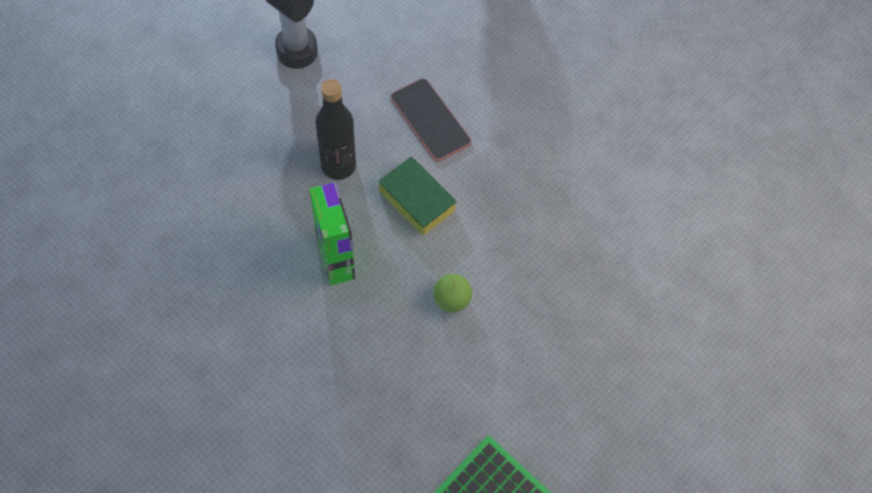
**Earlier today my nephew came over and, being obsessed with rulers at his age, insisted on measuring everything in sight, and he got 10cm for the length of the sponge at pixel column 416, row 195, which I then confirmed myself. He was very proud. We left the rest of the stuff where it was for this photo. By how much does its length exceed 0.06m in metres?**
0.04m.

